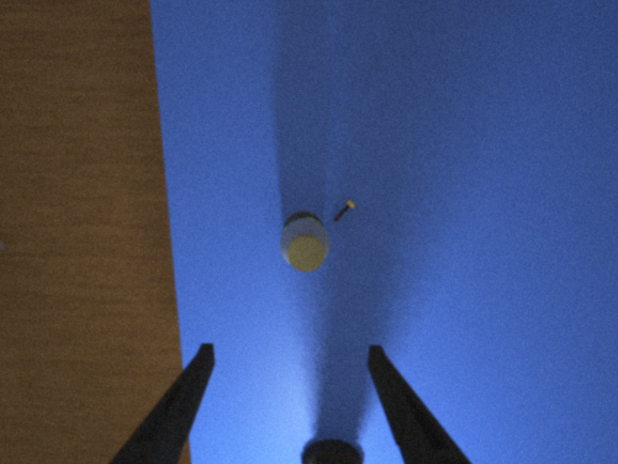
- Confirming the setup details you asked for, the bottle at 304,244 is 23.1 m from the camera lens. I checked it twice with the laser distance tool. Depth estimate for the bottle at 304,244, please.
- About 23.1 cm, going by the photo. Is 23.1 m a typo?
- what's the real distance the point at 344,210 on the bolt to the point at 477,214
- about 15 cm
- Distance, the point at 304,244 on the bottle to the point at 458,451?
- about 16.2 cm
